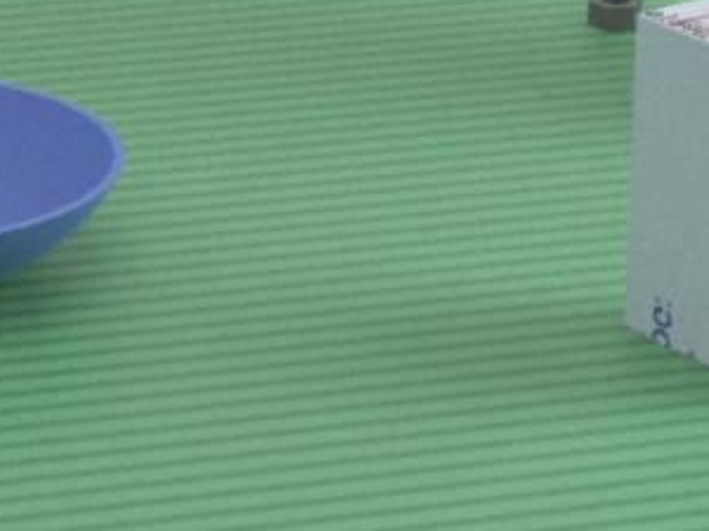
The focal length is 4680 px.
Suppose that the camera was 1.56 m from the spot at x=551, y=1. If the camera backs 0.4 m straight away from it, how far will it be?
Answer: 1.96 m
